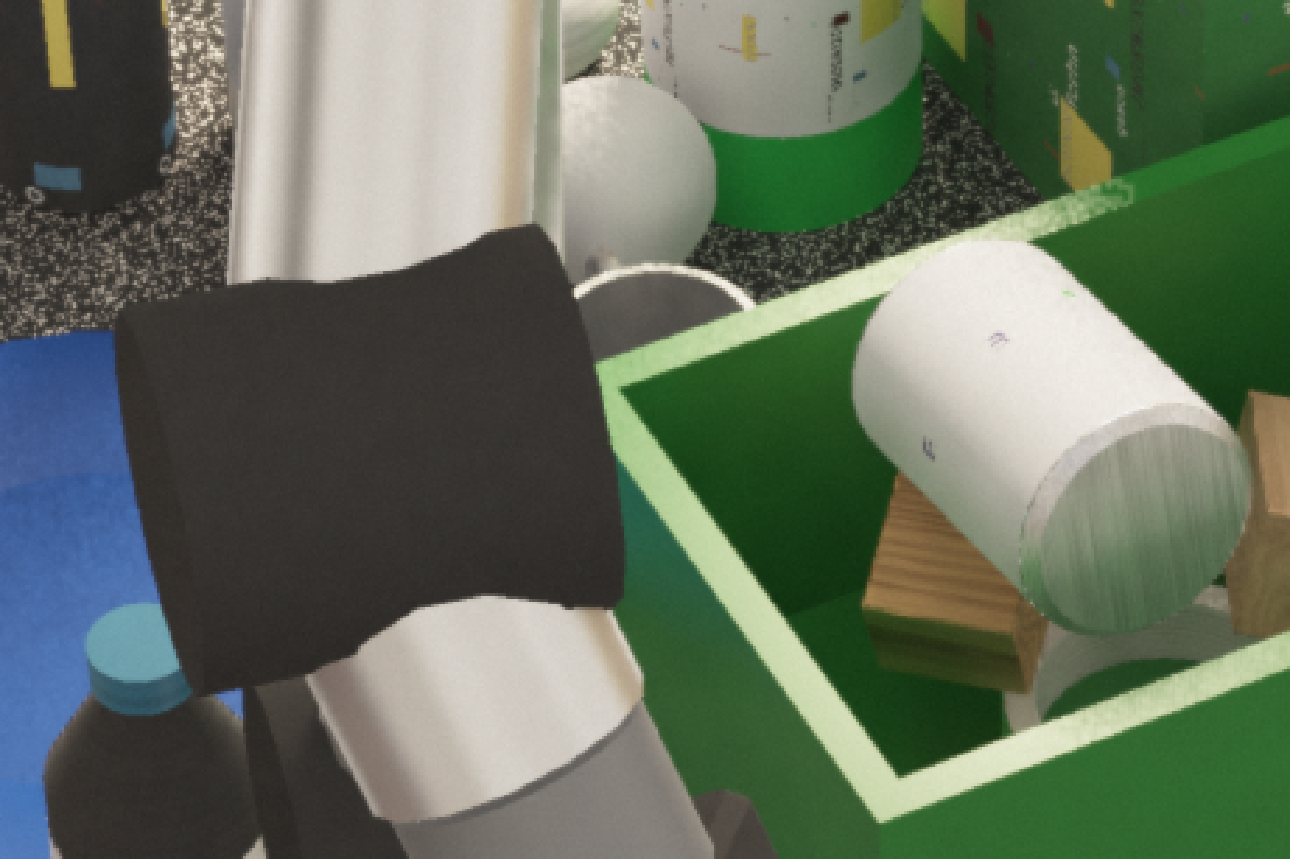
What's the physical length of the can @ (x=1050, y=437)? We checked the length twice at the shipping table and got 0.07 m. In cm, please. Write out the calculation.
True size = 7.0 cm (from the question)
So the length is 7.0 cm.
